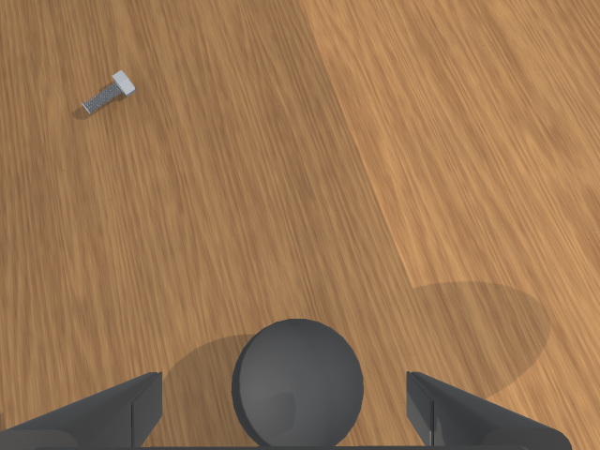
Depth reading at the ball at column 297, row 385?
Roughly 20.9 centimeters.
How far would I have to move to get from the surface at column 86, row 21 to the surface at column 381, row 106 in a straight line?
Roughly 23.8 centimeters.
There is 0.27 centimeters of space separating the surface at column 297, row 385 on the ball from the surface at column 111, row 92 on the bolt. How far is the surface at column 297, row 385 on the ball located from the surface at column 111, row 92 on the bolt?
About 24.3 centimeters, going by the photo. Is 0.27 centimeters a typo?
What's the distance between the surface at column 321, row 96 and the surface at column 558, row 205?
Roughly 17.2 centimeters.
